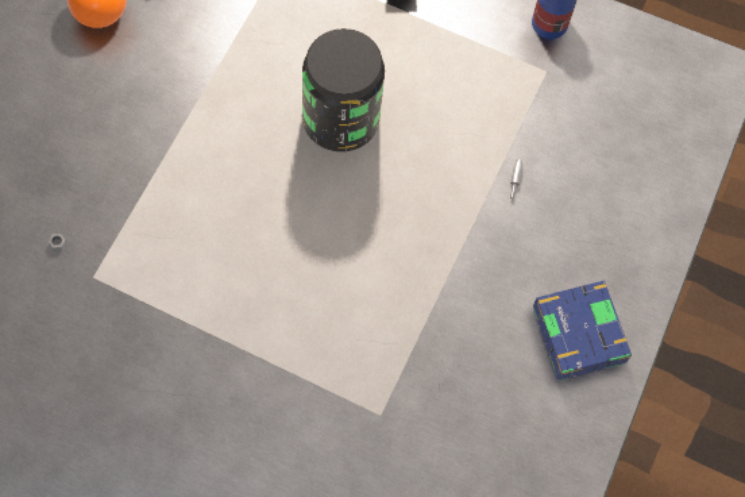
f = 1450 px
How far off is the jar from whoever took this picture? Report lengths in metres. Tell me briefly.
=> Approximately 1.49 metres.
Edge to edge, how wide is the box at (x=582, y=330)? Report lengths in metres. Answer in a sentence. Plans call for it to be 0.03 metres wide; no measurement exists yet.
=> It measures about 0.08 metres.
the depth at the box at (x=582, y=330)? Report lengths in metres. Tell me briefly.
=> Approximately 1.5 metres.
